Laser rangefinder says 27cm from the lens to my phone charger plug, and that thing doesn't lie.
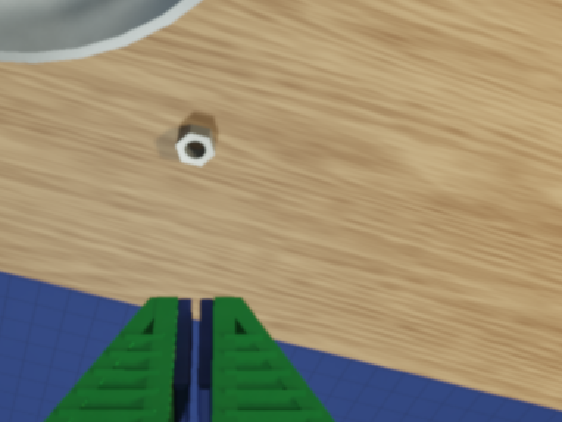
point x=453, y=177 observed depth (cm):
30
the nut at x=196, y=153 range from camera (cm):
29
